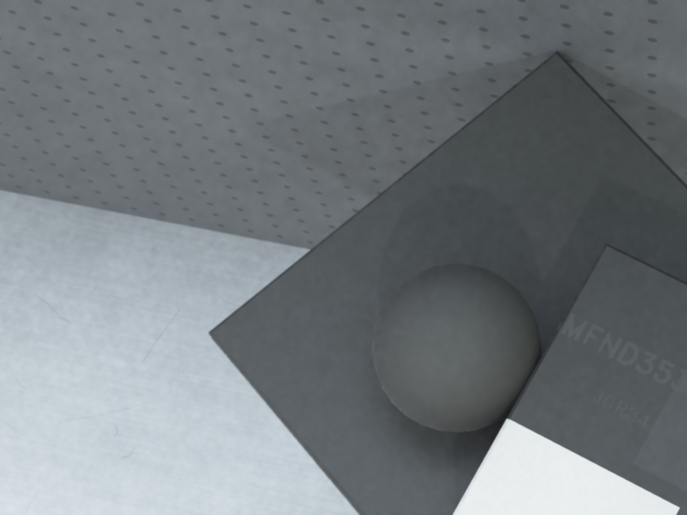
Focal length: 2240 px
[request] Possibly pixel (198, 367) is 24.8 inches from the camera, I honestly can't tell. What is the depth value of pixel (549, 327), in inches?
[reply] 21.6 inches.
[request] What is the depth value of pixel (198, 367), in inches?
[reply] 30.8 inches.
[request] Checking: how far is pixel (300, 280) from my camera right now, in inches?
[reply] 22.1 inches.
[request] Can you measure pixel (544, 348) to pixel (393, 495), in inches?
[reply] 2 inches.
